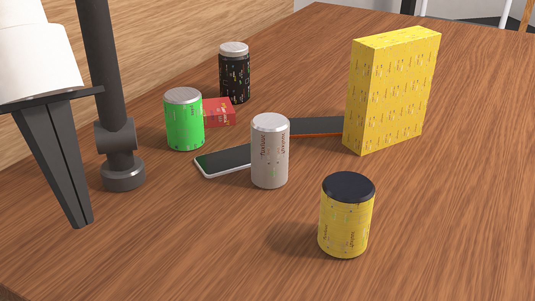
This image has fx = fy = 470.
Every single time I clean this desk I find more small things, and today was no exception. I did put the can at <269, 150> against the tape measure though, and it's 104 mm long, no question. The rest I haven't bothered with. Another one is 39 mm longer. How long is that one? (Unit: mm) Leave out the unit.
143
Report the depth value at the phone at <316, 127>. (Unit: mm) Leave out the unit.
789
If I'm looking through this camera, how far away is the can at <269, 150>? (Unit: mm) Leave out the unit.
613
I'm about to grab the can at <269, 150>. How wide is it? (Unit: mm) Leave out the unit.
50
